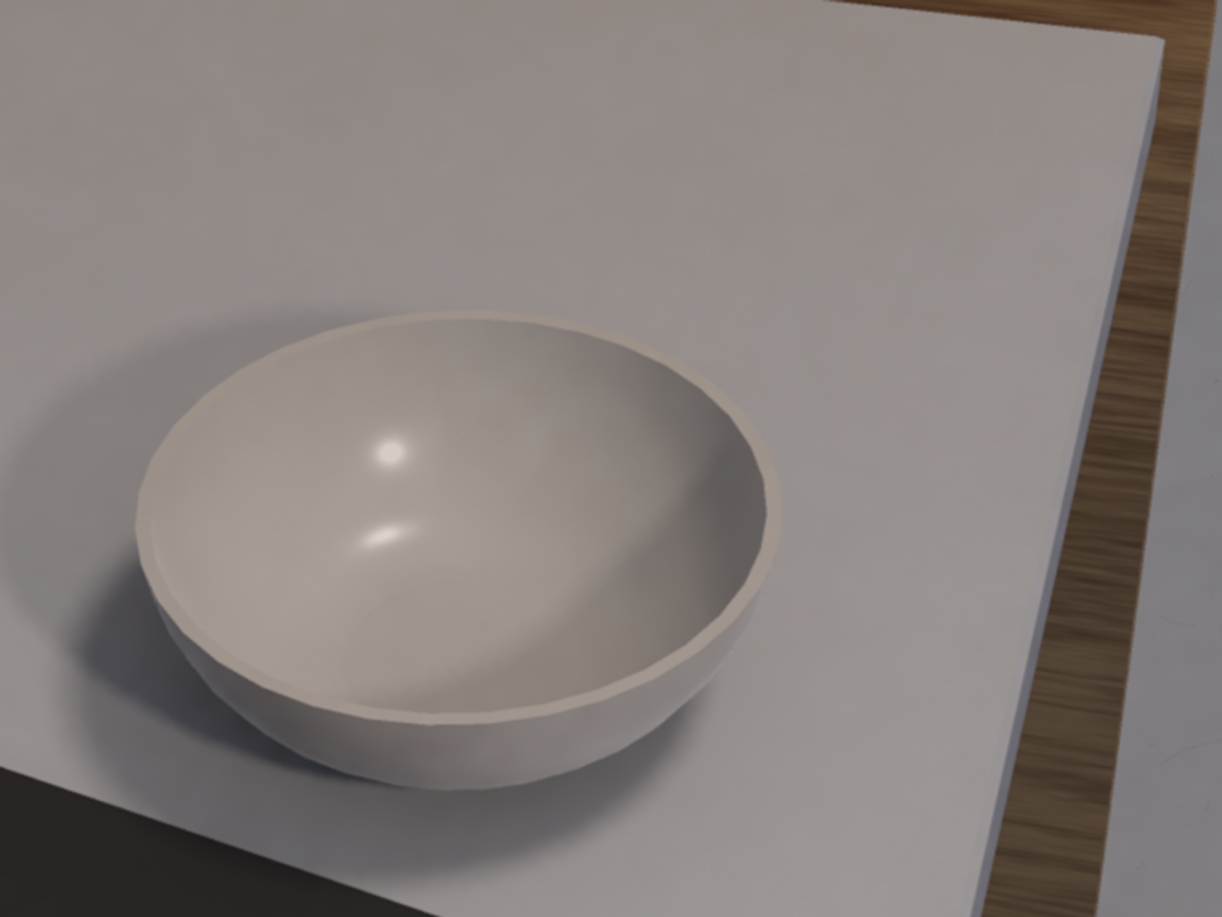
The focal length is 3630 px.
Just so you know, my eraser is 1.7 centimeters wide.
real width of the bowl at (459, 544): 12.2 centimeters.
